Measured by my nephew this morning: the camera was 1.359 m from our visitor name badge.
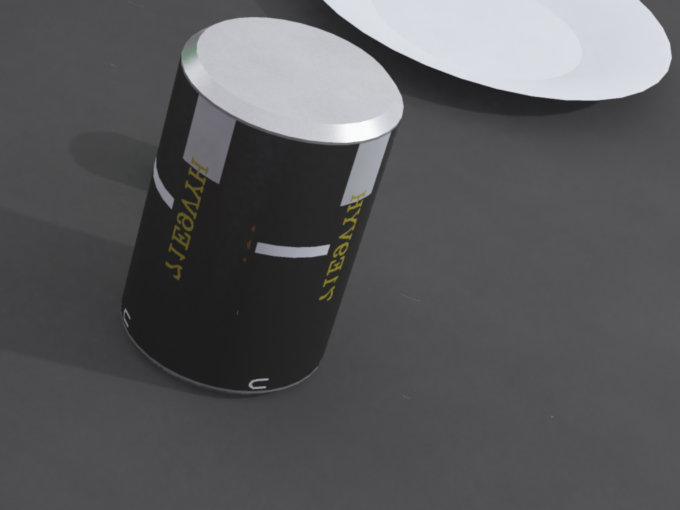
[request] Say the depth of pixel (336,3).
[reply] ~0.827 m
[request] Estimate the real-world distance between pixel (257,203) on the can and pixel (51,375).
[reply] ~0.095 m
